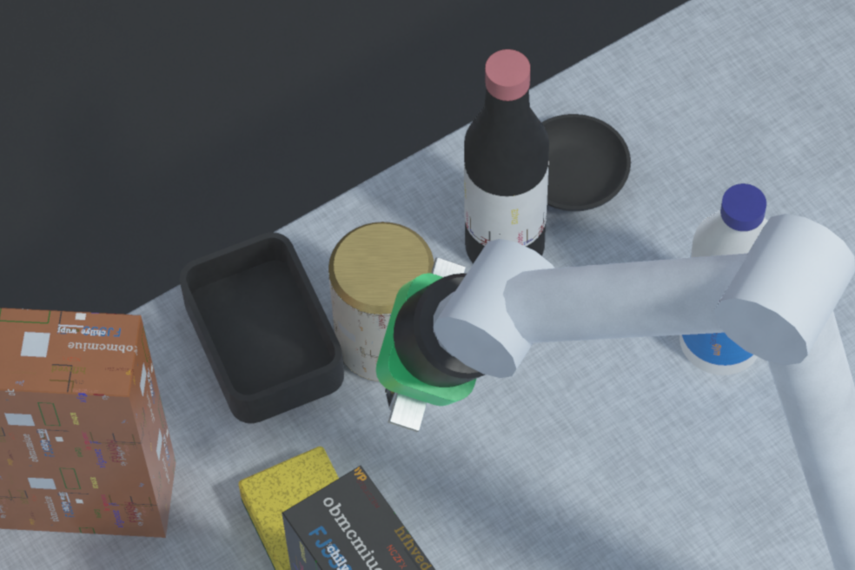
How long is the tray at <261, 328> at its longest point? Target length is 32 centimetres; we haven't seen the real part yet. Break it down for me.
Depth: about 182.5 cm
Endpoints: (227, 247), (297, 406)
Apparent size = sqrt((297 - 227)^2 + (406 - 247)^2) = 174 px
Focal length: about 2520 px
Physical size = depth * apparent size / focal length = 182.5 * 174 / 2520 = 12.6 cm
